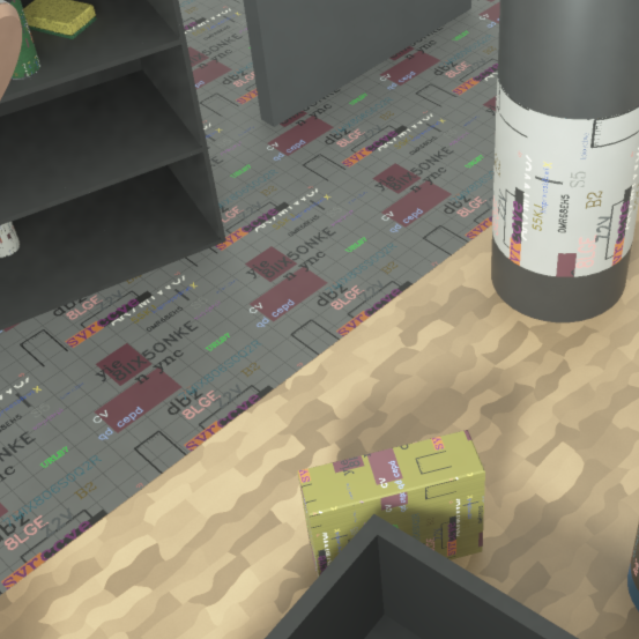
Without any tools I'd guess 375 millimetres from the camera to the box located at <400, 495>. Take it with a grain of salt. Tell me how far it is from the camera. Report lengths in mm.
520 millimetres
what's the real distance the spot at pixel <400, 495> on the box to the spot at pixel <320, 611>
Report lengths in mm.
69 millimetres
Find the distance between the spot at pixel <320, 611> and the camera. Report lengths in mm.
485 millimetres
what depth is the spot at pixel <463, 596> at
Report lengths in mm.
482 millimetres
